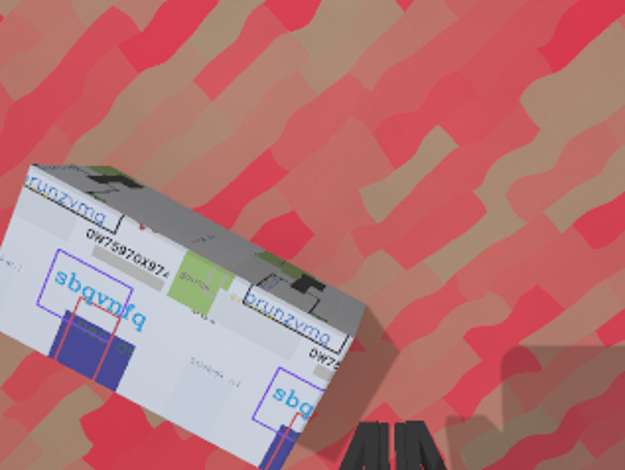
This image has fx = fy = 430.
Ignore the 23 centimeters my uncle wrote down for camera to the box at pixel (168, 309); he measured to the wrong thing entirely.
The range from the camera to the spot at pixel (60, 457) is 16.2 centimeters.
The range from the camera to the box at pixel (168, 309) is 11.1 centimeters.
